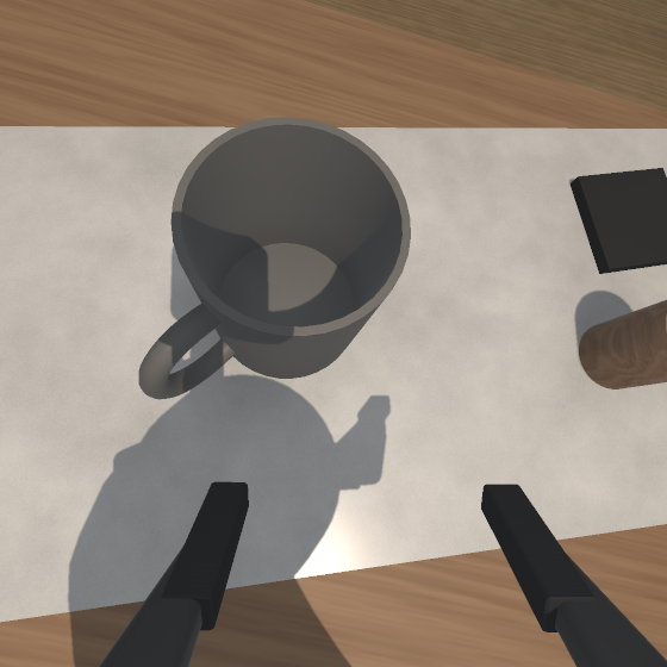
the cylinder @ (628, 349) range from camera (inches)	9
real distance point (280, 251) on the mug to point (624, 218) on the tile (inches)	8
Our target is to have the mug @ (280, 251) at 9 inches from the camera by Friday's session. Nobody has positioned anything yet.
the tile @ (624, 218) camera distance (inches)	11
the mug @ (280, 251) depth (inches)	10
